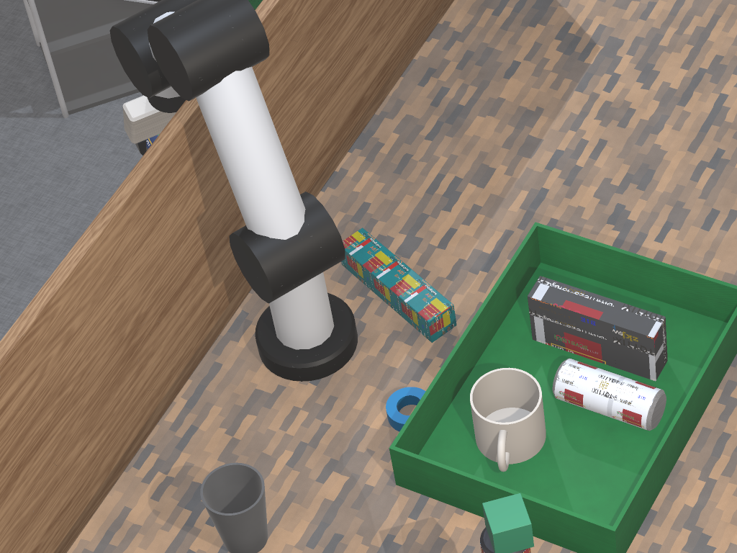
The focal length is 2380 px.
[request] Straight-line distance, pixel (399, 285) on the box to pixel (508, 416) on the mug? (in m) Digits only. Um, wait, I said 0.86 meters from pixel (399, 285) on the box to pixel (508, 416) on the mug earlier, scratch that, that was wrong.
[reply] 0.24
